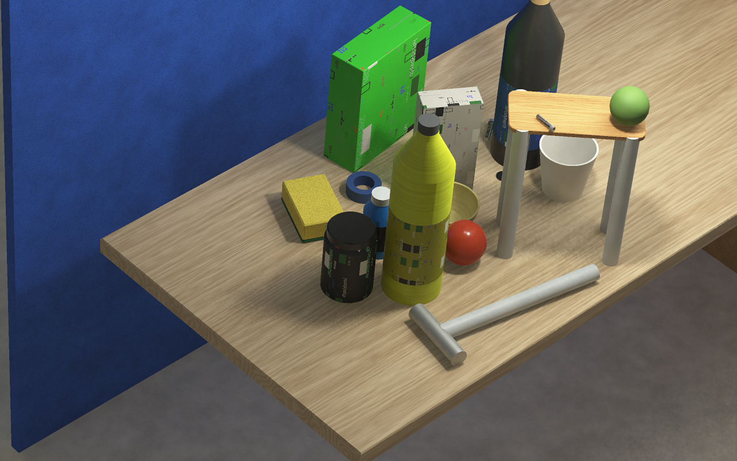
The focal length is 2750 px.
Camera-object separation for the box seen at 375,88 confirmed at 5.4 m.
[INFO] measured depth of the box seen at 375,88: 5.4 m
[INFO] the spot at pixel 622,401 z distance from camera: 6.2 m
